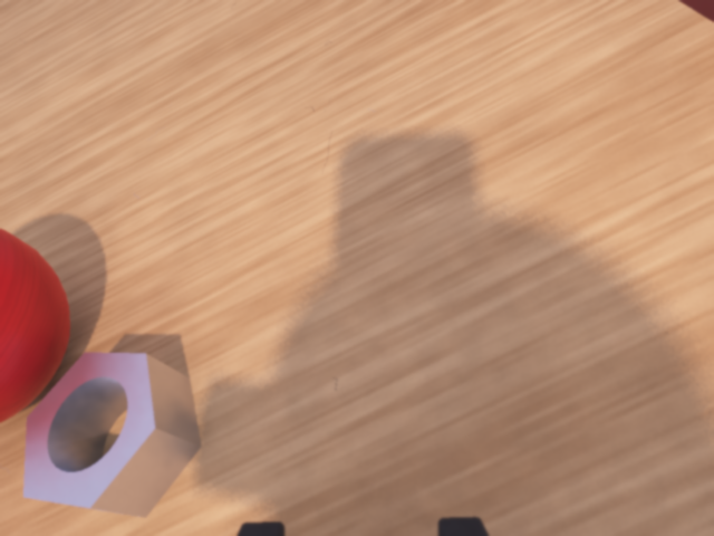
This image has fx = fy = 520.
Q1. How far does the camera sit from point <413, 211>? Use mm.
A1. around 161 mm

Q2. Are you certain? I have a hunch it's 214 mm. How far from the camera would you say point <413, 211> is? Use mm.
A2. around 161 mm

